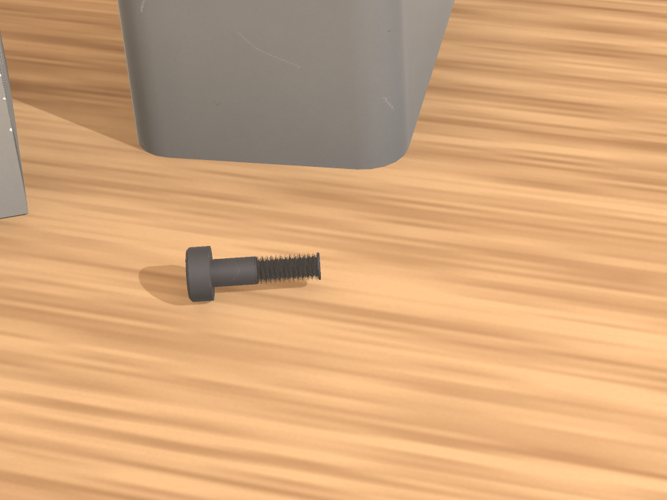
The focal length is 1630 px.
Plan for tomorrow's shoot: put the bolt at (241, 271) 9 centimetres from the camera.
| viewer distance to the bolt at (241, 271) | 33.5 centimetres. |
